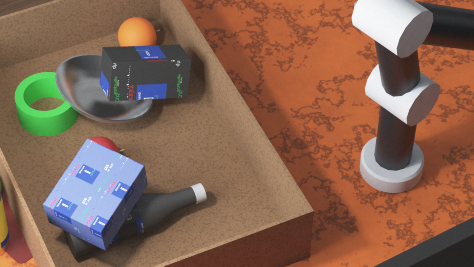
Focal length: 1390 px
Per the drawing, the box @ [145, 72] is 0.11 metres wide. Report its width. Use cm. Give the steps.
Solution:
Real size = 11.0 cm (your figure)
No estimate is needed, so the answer is 11.0 cm.
